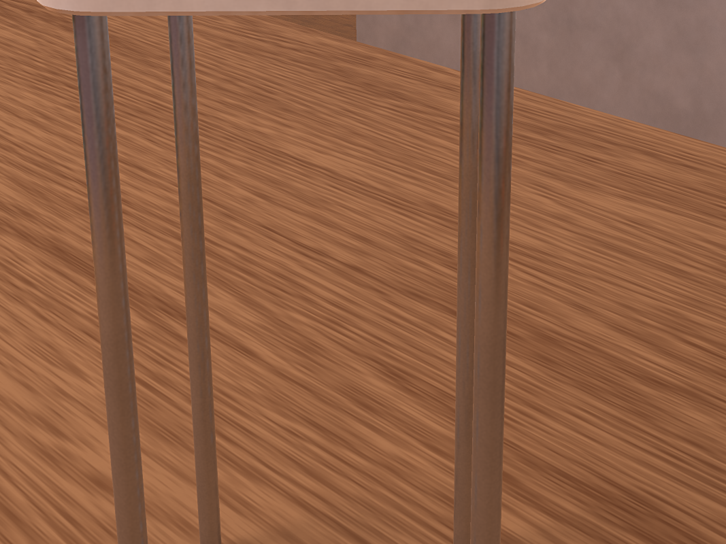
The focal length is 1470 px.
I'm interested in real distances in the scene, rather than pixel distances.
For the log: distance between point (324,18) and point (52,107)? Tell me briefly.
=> 442.6 cm or so.
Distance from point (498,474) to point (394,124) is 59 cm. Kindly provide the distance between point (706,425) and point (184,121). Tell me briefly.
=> Straight line: 23.9 cm.
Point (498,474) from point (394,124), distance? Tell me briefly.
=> 59 cm, going by the figure you gave.
